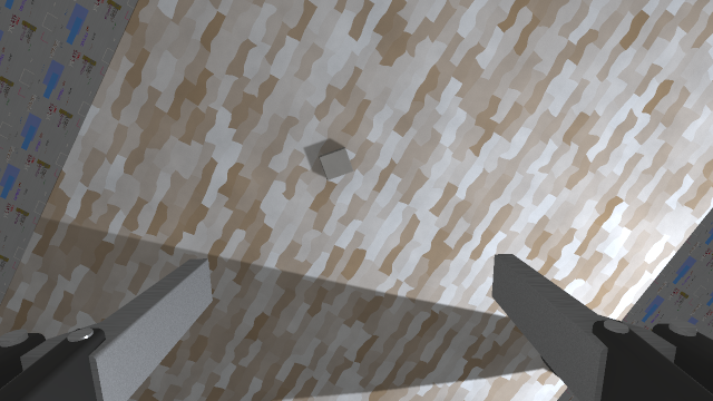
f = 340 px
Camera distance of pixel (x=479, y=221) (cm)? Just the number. 43.8
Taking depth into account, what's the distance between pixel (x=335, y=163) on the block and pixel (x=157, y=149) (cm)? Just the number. 20.8
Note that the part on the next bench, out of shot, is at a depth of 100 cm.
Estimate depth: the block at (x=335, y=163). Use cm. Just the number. 39.7
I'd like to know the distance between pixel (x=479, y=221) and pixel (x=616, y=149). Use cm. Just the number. 18.9
